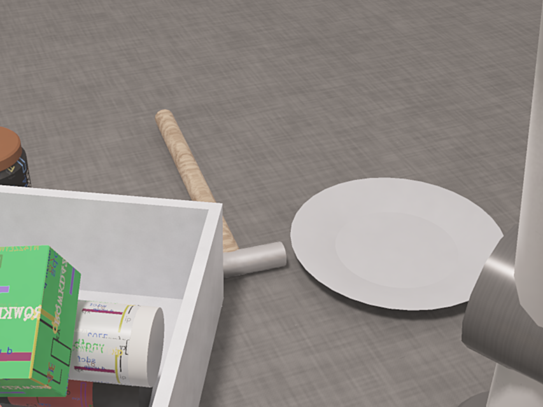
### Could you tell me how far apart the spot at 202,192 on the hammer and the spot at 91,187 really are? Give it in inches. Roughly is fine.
6

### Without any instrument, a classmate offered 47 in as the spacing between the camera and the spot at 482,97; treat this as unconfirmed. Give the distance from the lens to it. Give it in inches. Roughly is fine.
50

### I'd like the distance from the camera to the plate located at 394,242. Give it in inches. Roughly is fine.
39

